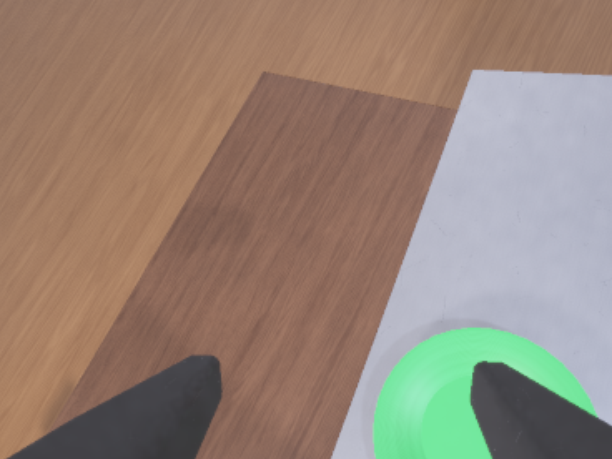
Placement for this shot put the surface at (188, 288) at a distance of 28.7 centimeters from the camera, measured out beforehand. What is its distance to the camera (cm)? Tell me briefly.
Based on your figure, 28.7 centimeters.
